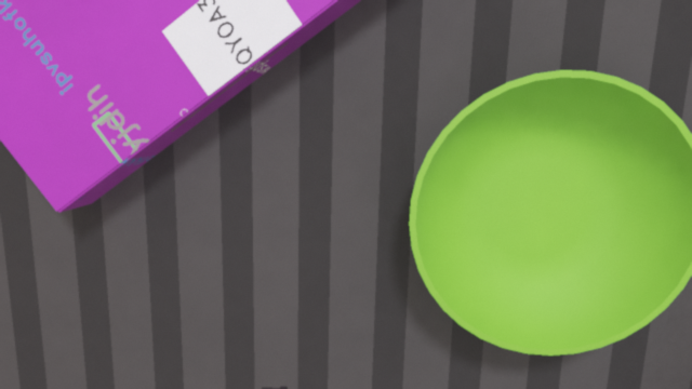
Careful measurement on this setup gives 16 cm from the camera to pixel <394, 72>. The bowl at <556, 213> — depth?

around 16.2 cm

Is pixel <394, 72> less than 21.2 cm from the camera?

yes

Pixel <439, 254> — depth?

around 15.8 cm

